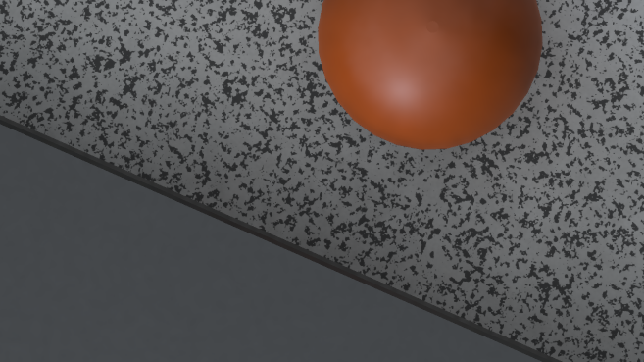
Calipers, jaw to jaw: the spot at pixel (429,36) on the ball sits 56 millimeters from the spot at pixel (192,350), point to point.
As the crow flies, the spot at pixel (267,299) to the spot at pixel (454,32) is 46 millimeters.
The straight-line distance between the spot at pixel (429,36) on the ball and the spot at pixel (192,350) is 56 millimeters.
